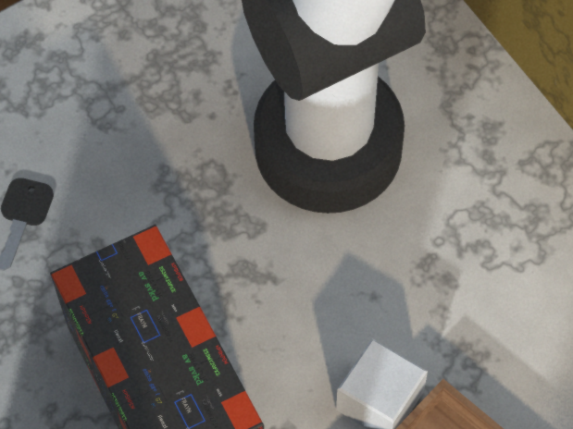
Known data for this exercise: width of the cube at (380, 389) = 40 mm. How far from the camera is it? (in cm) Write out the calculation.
Physical span = 4.0 cm (your figure)
Edge pixels: (350, 371), (412, 409)
Apparent span = √((412 − 350)² + (409 − 371)²) = 73 px
Focal length ≈ 1690 px
Distance from the camera = focal length × physical span ÷ apparent span = 1690 × 4.0 ÷ 73 = 92.6 cm
